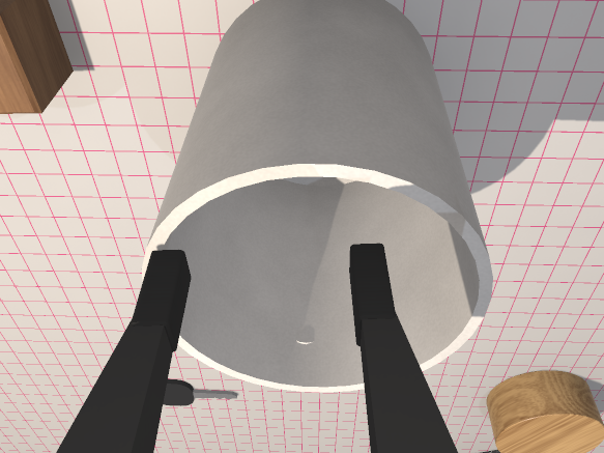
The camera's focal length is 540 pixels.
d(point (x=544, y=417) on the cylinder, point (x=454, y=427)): 8 centimeters
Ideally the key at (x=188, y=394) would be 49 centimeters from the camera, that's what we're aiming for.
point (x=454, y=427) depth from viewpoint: 36 centimeters
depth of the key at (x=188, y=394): 34 centimeters
